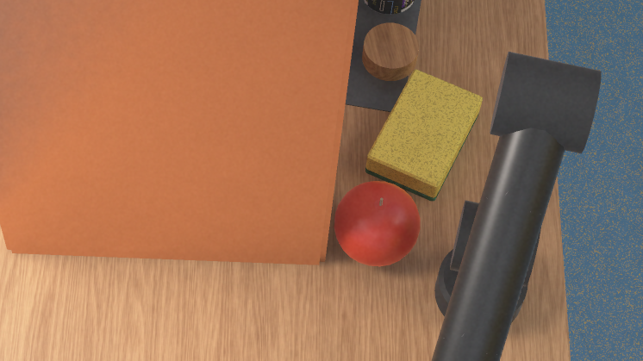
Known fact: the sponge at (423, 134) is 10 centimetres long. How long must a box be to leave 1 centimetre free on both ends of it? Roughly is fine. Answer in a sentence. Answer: That would be 12 centimetres.
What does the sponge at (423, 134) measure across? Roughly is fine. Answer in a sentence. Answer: In reality, the sponge at (423, 134) is 6 centimetres wide.
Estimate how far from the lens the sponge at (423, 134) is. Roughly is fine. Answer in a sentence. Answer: The sponge at (423, 134) sits 129 centimetres from the camera.
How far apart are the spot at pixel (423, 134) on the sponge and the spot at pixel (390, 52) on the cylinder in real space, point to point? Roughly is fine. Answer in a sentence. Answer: The direct distance between the spot at pixel (423, 134) on the sponge and the spot at pixel (390, 52) on the cylinder works out to 9 centimetres.
